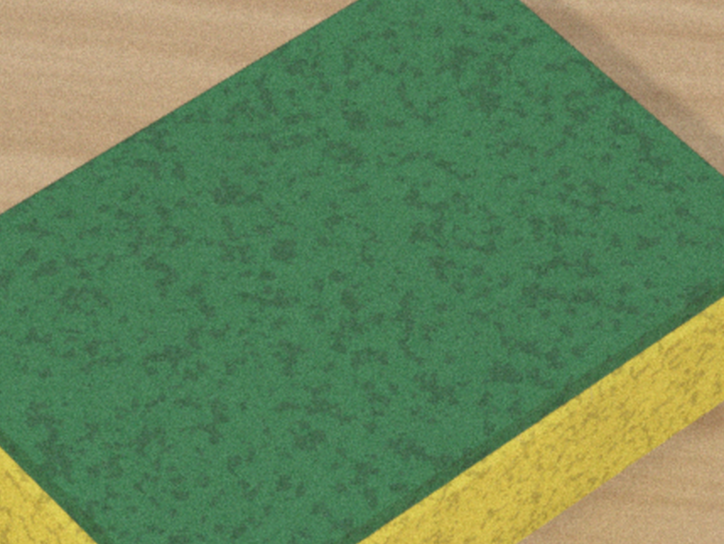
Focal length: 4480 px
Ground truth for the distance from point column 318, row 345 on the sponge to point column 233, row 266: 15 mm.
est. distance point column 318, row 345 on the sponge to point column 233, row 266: 15 mm
